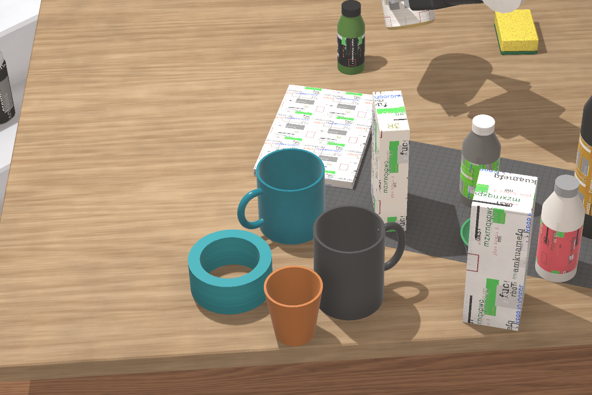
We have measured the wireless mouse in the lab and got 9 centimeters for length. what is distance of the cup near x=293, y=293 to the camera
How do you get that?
Actual size ≈ 9.7 cm
Endpoints: (293, 265), (293, 345)
Size in the image = 345 − 265 = 80 px
Focal length ≈ 1310 px
Distance = focal length × actual size / size in the image = 1310 × 9.7 / 80 = 158.8 cm
